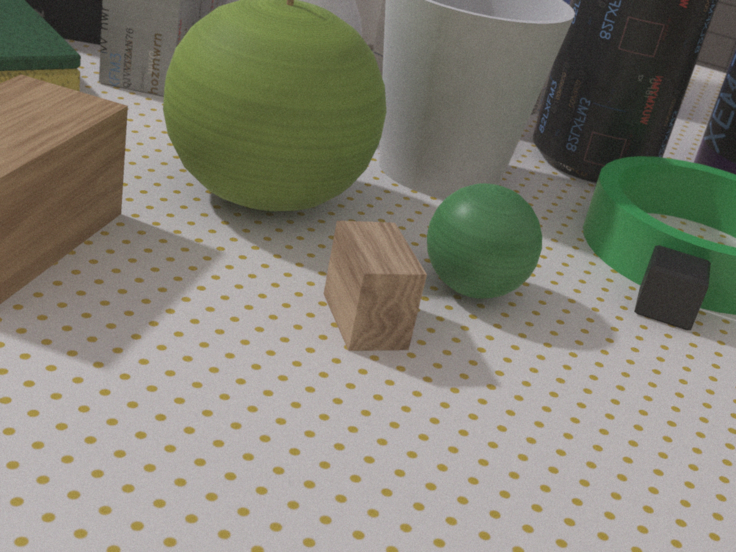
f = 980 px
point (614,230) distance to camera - 38 centimetres
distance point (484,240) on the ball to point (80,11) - 28 centimetres
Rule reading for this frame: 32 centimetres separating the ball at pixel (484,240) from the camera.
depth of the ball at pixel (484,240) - 32 centimetres
